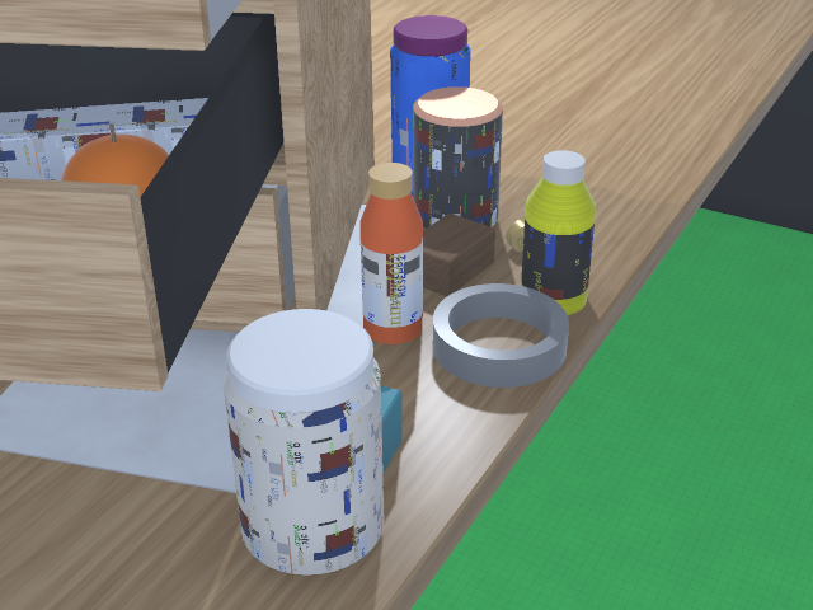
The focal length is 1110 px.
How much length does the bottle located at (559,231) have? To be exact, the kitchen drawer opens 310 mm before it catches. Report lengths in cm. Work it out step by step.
Depth: about 82.2 cm
Edge pixels: (553, 298), (565, 152)
Span in pixels = sqrt((565 - 553)^2 + (298 - 152)^2) = 146 px
Real span = depth * span in pixels / focal length = 82.2 * 146 / 1110 = 10.8 cm
